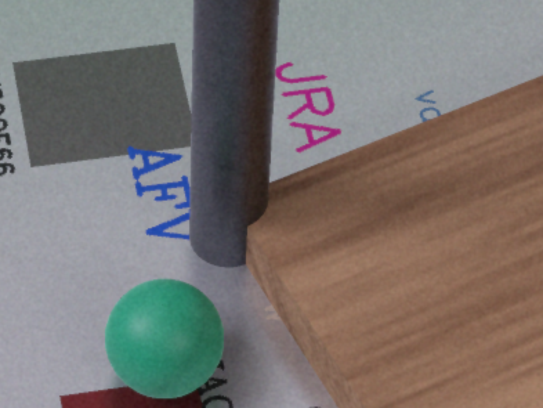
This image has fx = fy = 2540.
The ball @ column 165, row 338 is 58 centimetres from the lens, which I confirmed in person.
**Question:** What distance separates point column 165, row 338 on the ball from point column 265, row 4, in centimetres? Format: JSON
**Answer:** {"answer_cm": 8}

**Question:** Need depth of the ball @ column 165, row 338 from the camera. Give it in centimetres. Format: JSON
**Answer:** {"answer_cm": 58}

